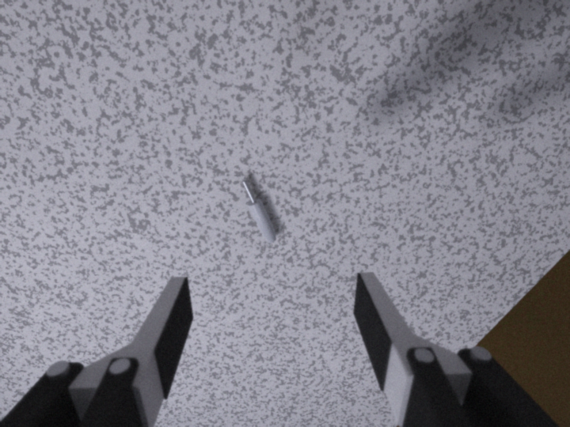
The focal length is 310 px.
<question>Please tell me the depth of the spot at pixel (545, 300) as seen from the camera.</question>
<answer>Approximately 58.2 in</answer>
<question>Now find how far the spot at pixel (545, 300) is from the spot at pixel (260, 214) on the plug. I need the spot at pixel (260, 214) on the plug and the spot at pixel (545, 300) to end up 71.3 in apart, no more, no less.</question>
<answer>Approximately 71.4 in</answer>
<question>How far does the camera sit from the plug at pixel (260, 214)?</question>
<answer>Approximately 8.8 in</answer>
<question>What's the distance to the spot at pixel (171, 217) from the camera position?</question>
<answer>Approximately 9.2 in</answer>
